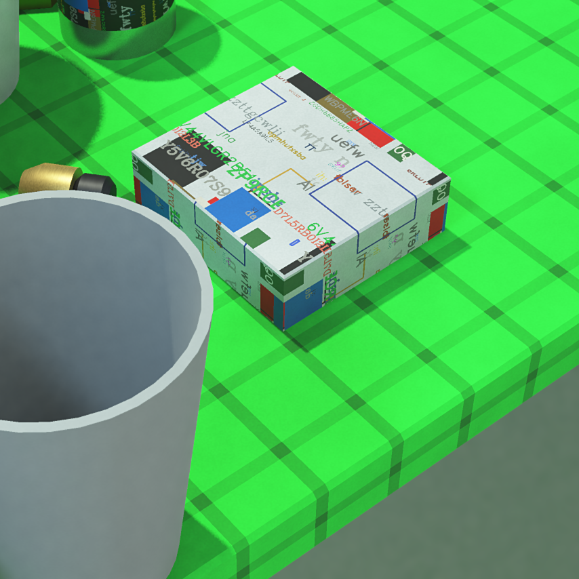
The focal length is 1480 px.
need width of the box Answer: 0.089 meters.
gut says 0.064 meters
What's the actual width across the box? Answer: 0.089 meters.
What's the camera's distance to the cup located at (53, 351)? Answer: 0.437 meters.
